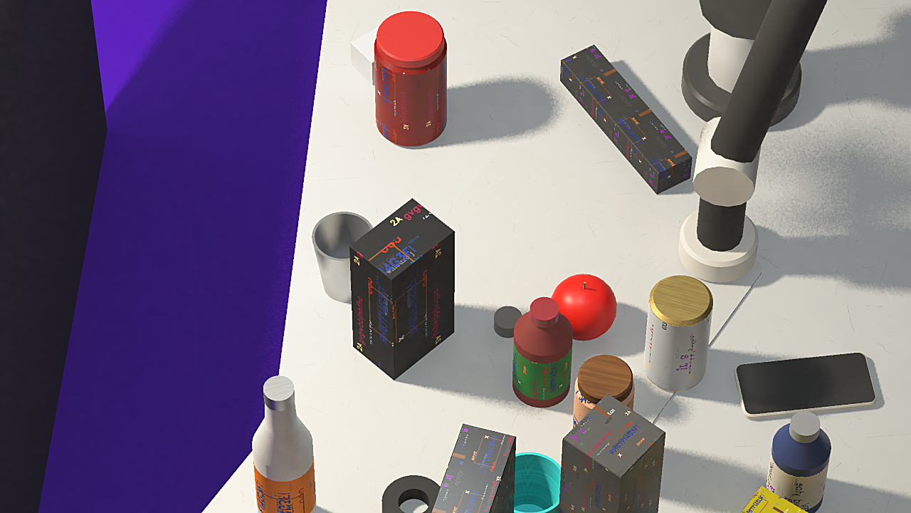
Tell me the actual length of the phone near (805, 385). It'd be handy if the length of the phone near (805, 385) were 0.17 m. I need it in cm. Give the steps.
Depth ~ 334.8 cm
Opposite edges: (738, 392), (871, 378)
Span in the image = sqrt((871 - 738)**2 + (392 - 378)**2) = 134 px
Focal length ~ 3180 px
Physical span = depth * span in the image / focal length = 334.8 * 134 / 3180 = 14.1 cm
